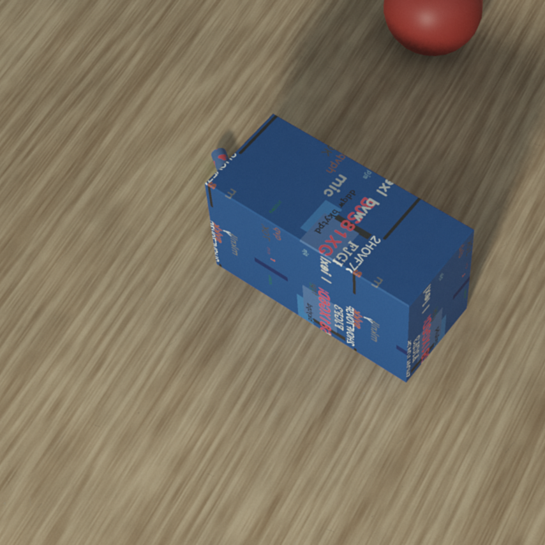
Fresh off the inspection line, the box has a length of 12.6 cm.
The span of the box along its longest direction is 12.6 cm.
